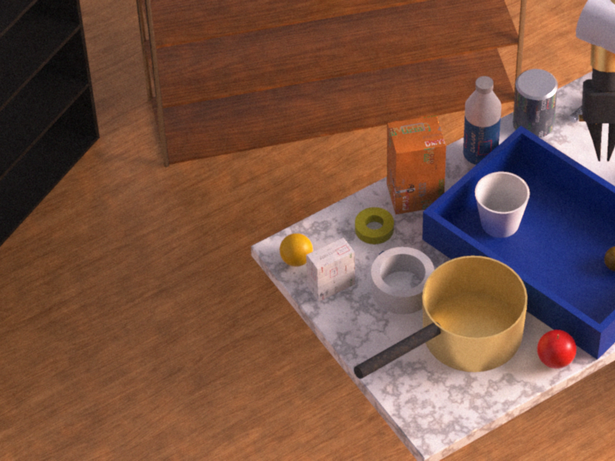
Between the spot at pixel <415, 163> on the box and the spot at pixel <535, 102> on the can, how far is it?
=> 0.9 feet
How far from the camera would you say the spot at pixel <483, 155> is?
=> 12.6 feet
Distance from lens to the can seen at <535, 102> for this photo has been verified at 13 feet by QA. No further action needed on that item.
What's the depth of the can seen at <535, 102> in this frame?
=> 13 feet
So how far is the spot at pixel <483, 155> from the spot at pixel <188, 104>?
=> 4.9 feet
